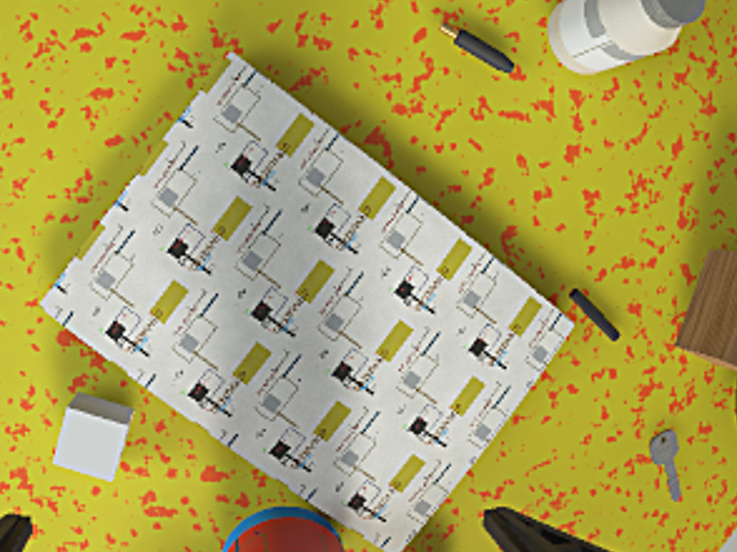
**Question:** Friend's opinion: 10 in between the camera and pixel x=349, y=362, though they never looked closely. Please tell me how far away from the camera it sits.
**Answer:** 14.6 in.

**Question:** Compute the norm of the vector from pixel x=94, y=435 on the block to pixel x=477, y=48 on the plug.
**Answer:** 10.8 in.

